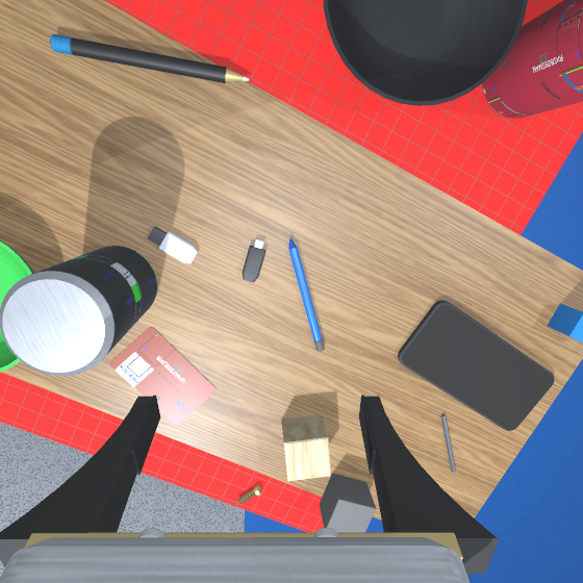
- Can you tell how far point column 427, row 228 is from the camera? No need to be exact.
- 38 cm
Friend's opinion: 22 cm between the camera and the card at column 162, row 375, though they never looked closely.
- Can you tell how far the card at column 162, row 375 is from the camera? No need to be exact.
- 39 cm
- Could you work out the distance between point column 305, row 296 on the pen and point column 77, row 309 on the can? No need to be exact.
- 19 cm
